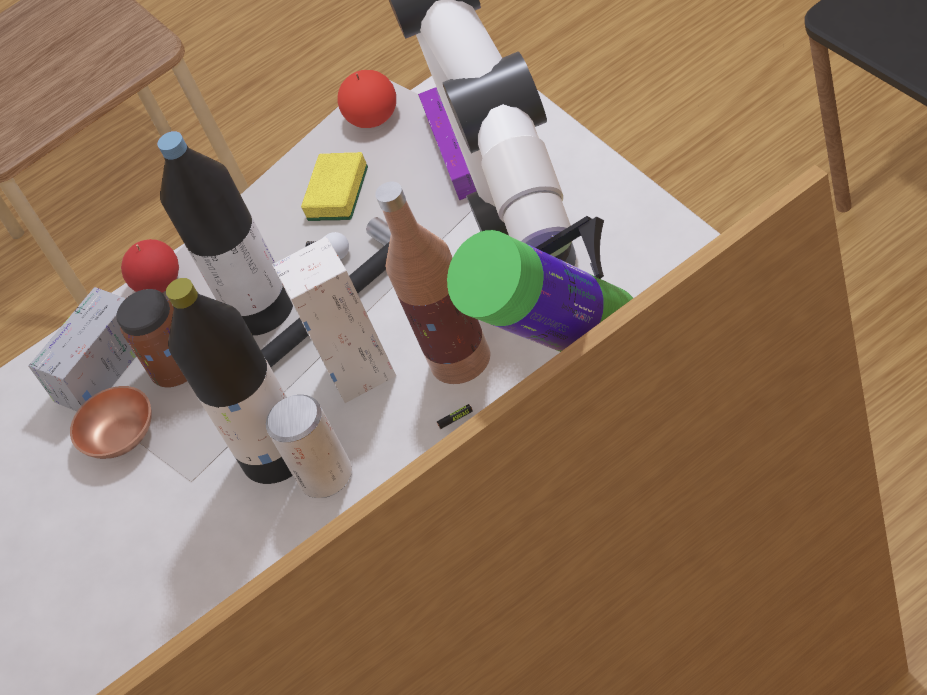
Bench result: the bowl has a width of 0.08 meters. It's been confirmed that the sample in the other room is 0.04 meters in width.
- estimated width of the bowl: 0.08 meters
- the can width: 0.05 meters
